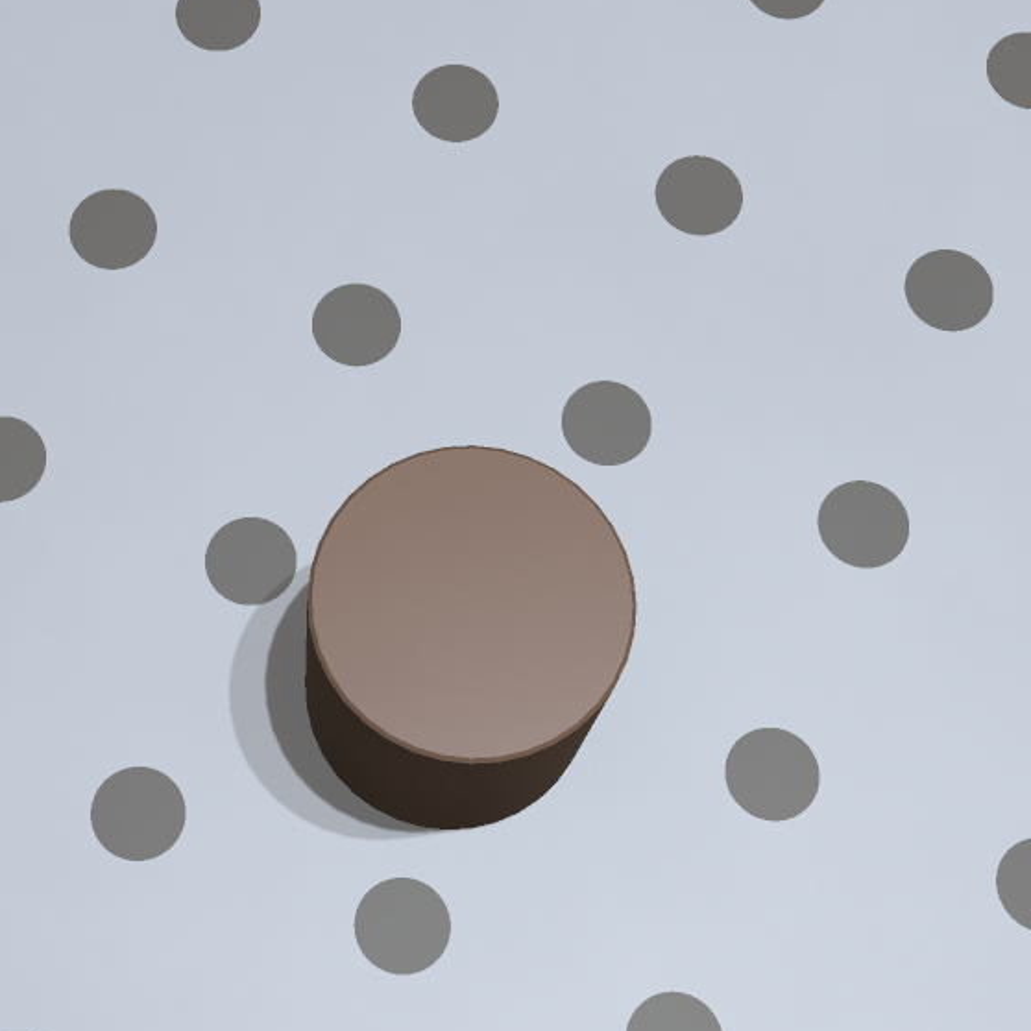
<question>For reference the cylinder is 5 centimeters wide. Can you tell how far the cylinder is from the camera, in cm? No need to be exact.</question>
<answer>It's 37 centimeters away.</answer>
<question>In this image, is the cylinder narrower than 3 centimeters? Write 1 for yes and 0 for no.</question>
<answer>0</answer>
